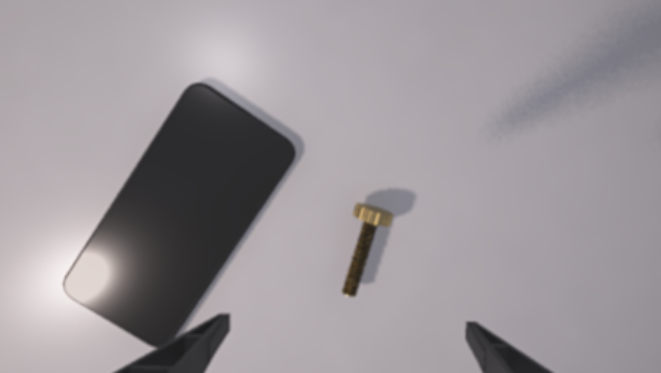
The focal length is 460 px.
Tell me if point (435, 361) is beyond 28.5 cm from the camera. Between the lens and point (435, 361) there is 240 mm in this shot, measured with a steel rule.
no
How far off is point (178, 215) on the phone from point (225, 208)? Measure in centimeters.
2.3 cm
